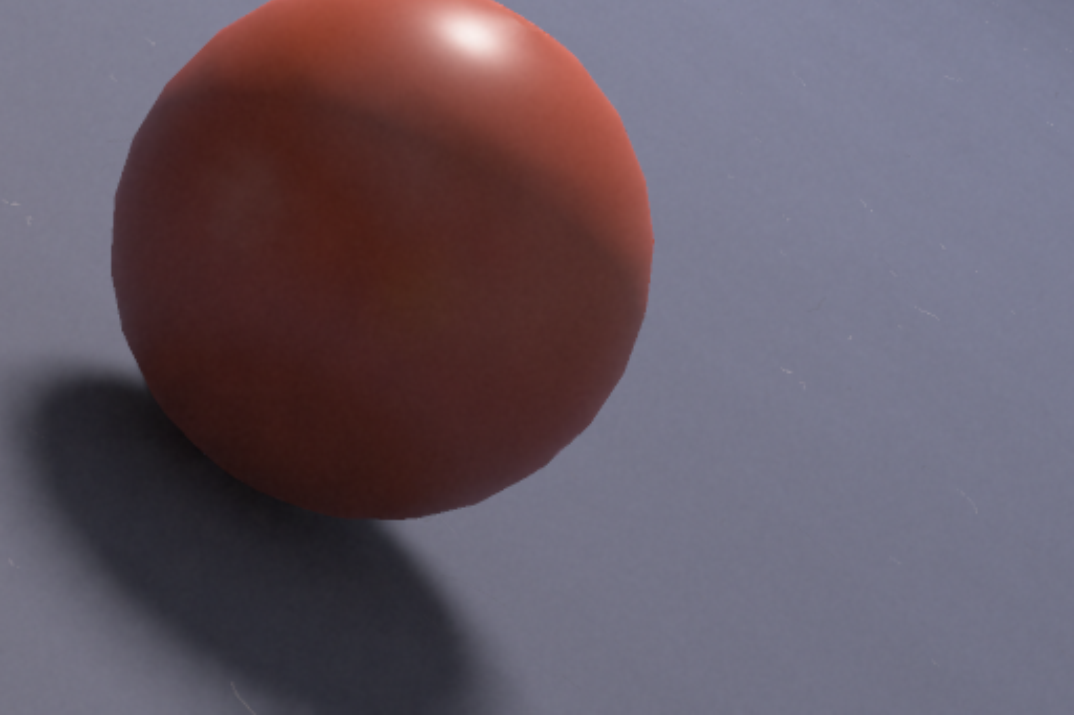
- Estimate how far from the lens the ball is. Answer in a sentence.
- Its depth is about 14.3 in.
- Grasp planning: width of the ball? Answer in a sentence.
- I'd put it at 2.2 in.
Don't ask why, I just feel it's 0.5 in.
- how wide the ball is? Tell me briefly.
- Roughly 2.2 in.
